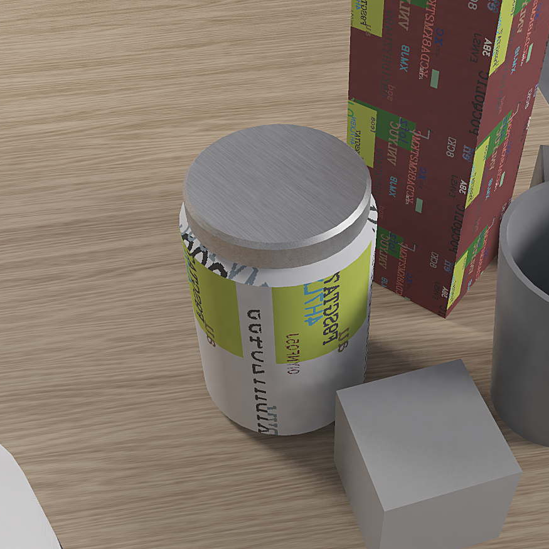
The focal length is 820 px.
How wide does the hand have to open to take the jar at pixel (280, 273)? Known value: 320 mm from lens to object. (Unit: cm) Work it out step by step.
Depth: about 32.0 cm (given)
Endpoints: (187, 275), (372, 283)
Apparent span = sqrt((372 - 187)^2 + (283 - 275)^2) = 185 px
Physical span = depth * apparent span / focal length = 32.0 * 185 / 820 = 7.2 cm
